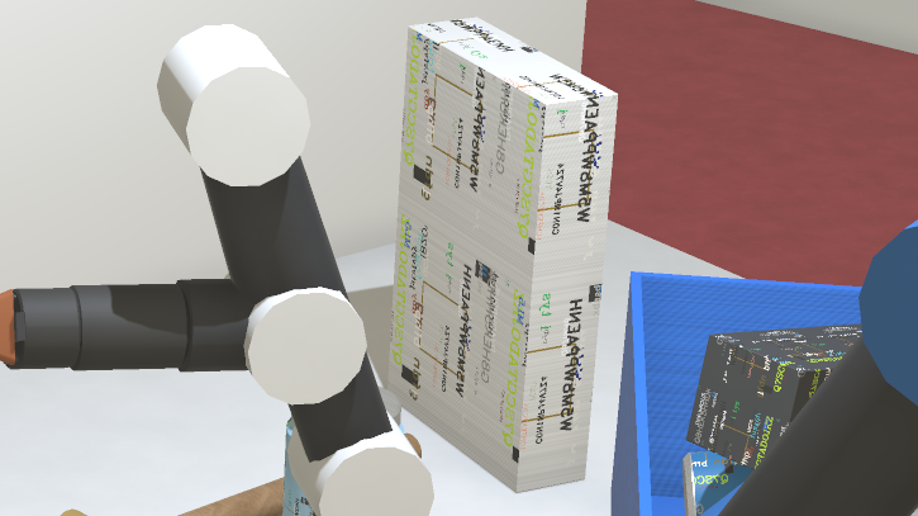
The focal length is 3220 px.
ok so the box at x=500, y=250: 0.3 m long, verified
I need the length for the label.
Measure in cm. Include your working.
Real size = 30.0 cm (your figure)
Answer: 30.0 cm
